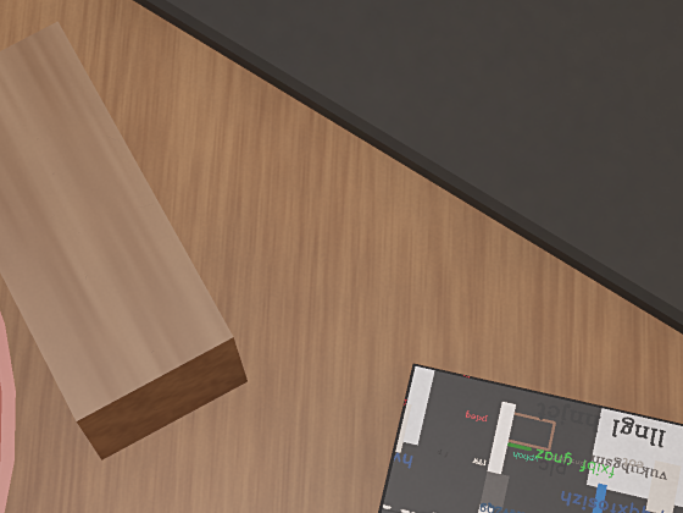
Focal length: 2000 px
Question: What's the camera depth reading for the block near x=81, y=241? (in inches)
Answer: around 17.8 in

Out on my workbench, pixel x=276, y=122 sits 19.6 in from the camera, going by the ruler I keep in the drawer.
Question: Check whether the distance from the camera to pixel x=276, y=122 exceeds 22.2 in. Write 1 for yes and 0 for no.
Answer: 0

